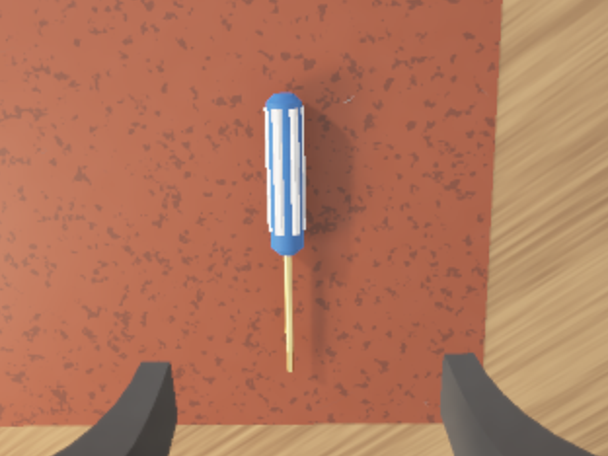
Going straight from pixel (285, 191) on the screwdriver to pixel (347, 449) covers 13 cm.
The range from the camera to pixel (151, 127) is 21 cm.
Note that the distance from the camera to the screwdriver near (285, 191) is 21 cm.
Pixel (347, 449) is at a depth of 27 cm.
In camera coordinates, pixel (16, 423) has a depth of 27 cm.
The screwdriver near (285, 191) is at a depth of 21 cm.
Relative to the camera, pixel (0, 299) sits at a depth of 24 cm.
